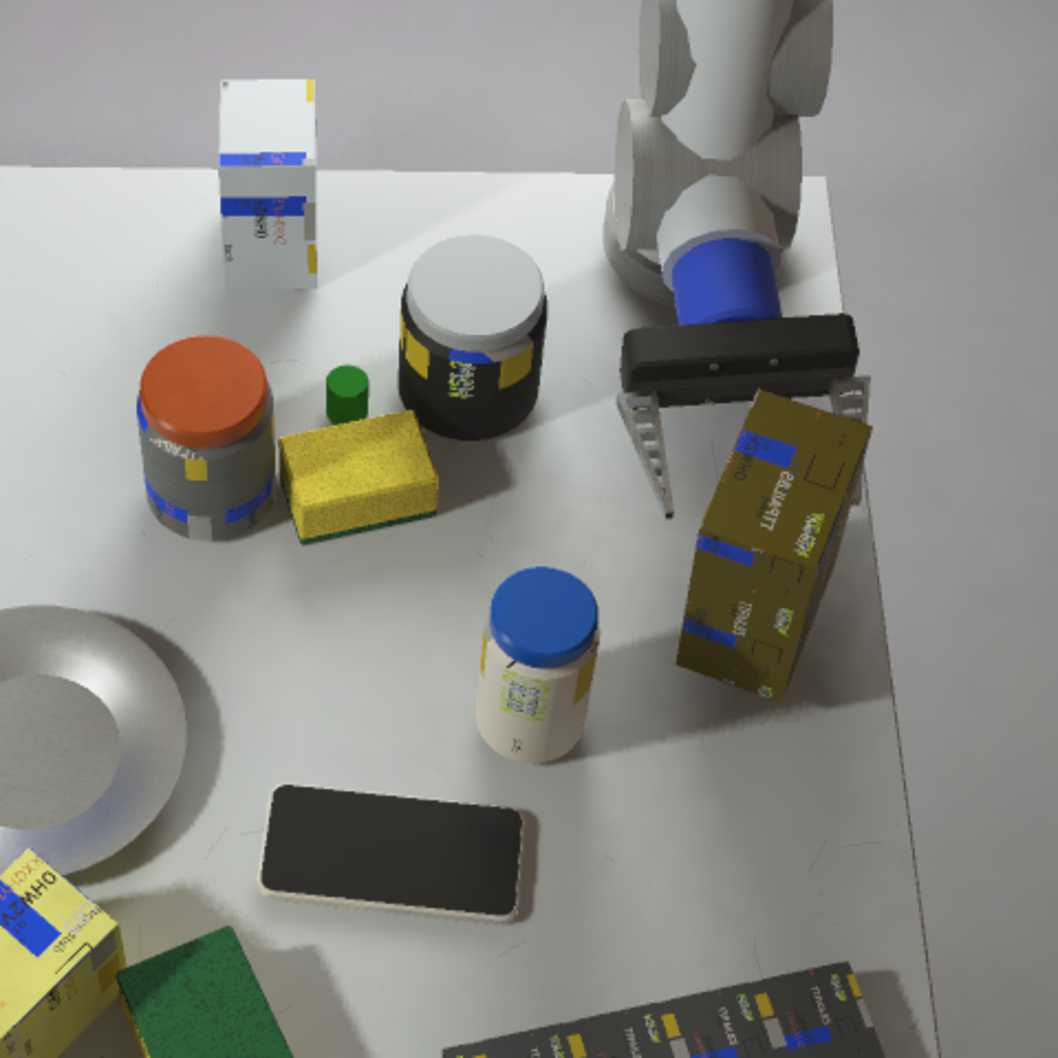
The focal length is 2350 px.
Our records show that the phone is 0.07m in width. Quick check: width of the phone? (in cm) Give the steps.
Actual size = 7.0 cm (from the question)
There's nothing to calculate: the width is 7.0 cm.
